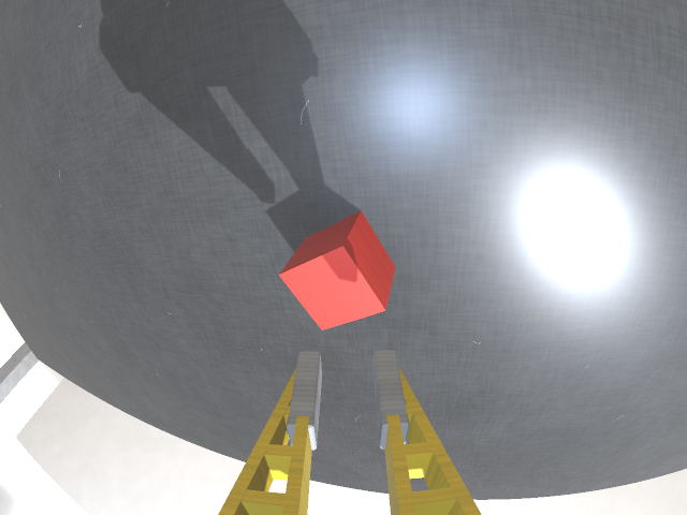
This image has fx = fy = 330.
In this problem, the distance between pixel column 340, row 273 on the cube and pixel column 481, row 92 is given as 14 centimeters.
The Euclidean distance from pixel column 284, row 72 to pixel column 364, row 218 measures 11.5 centimeters.
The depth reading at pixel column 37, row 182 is 31.9 centimeters.
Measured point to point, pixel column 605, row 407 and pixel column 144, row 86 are 57.7 centimeters apart.
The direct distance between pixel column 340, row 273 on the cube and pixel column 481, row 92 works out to 14 centimeters.
